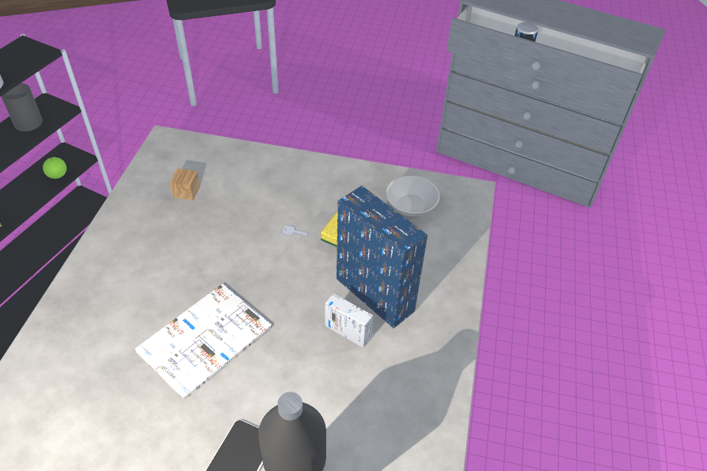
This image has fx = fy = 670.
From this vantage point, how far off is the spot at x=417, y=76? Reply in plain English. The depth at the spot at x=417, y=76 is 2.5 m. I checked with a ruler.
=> The answer is 2.5 m.
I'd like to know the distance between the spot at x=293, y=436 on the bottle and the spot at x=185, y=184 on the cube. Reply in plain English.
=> It comes to 0.584 m.
